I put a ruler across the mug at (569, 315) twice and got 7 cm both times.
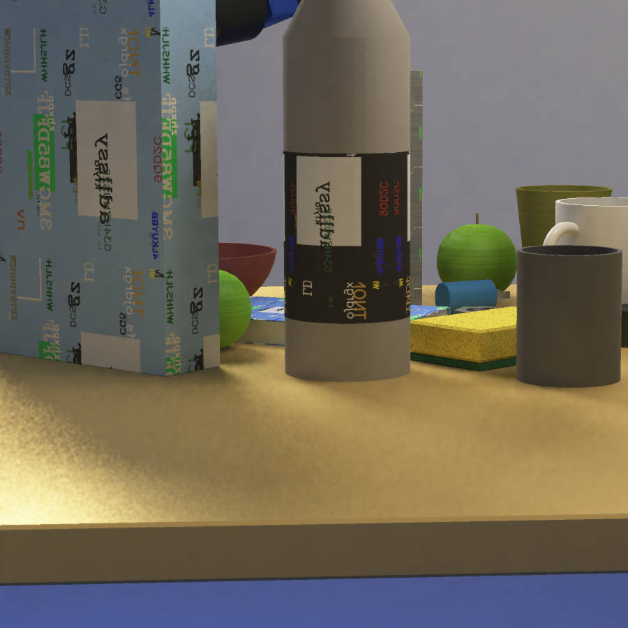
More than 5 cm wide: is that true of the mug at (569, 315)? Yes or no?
Yes
